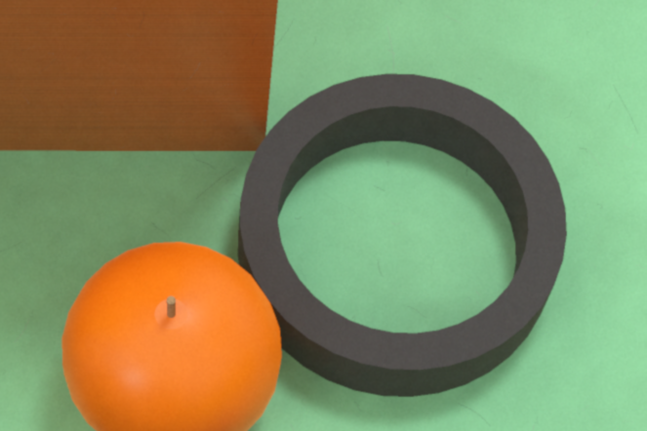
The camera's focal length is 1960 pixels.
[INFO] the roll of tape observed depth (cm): 61.9
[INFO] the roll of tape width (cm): 9.8
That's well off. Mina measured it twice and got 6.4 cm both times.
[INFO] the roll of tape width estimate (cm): 6.4
